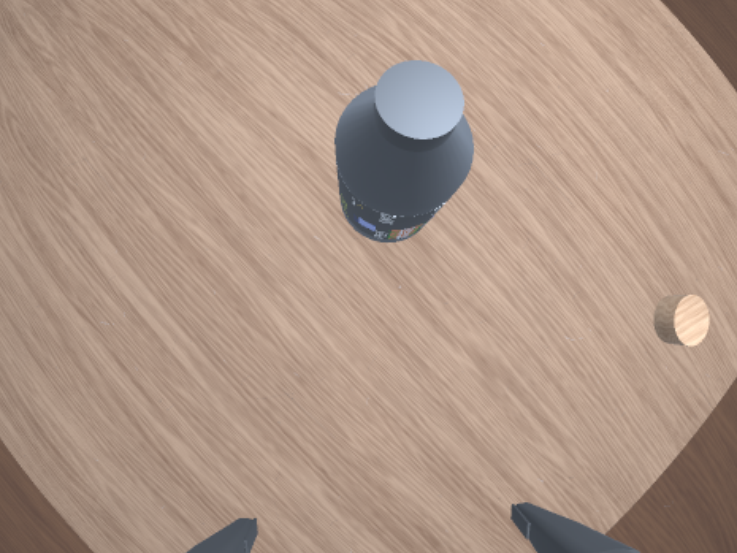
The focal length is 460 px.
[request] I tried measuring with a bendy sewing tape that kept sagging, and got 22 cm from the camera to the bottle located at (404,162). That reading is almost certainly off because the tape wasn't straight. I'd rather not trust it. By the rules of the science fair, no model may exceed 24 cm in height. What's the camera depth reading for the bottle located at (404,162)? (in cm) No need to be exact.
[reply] 17 cm
